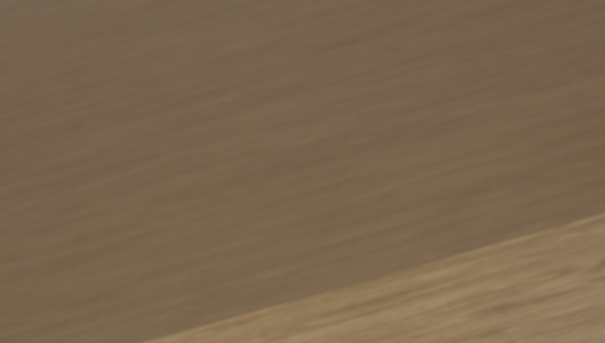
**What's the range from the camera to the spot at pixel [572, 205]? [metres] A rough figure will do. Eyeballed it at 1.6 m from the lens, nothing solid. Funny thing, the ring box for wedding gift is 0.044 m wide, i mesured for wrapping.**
Around 1.8 m

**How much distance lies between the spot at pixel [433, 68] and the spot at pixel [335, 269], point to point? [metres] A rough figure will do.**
Around 0.8 m

